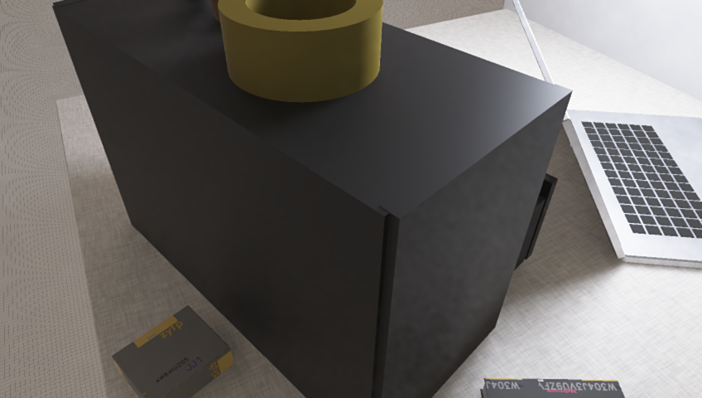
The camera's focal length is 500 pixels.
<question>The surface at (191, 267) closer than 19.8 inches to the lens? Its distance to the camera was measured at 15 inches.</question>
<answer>Yes.</answer>
